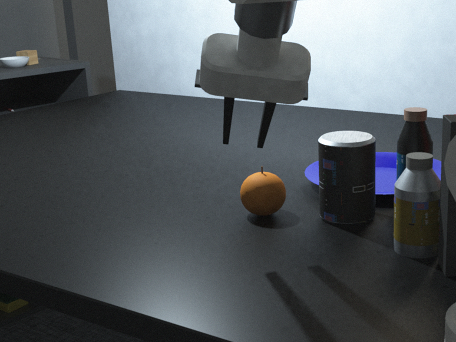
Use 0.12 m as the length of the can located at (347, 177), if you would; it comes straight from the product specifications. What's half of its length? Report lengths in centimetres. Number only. 6
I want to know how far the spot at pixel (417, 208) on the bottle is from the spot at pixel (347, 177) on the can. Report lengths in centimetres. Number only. 12.4
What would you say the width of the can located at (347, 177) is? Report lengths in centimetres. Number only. 7.1
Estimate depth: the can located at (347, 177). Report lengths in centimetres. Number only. 83.2
